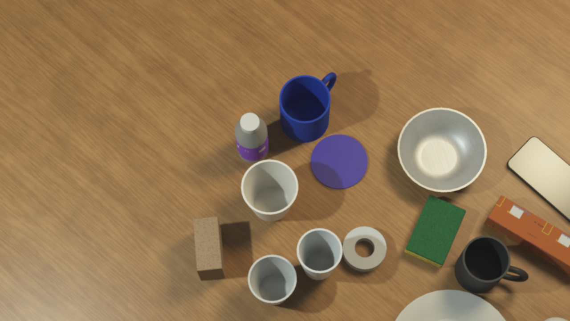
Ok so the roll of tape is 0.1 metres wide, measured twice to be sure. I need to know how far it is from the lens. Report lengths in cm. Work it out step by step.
Actual size = 10.0 cm, as given
Endpoints: (342, 249), (386, 249)
Size in pixels = 386 - 342 = 44 px
Focal length ≈ 1070 px
Distance from the camera = focal length · actual size / size in pixels = 1070 · 10.0 / 44 = 243.2 cm
